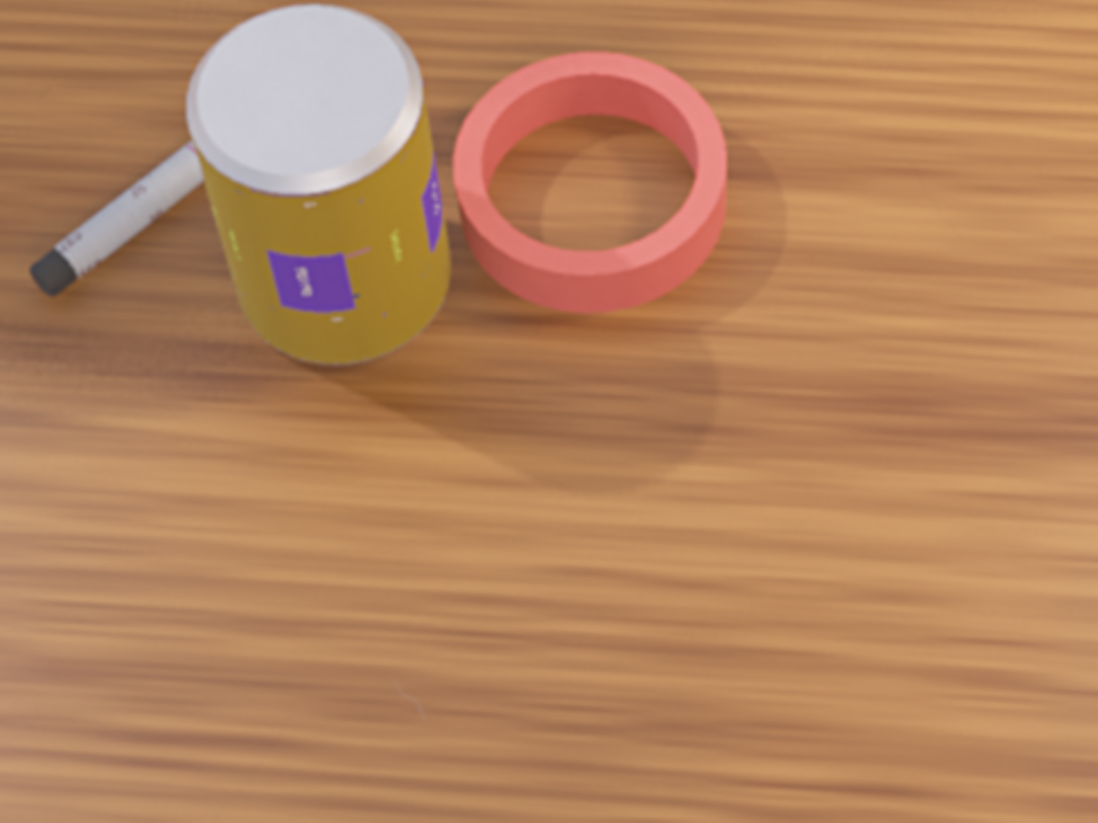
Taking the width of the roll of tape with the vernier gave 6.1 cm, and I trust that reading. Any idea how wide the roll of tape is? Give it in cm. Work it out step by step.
True span: about 6.1 cm (from the question)
There's nothing to calculate: the width is 6.1 cm.
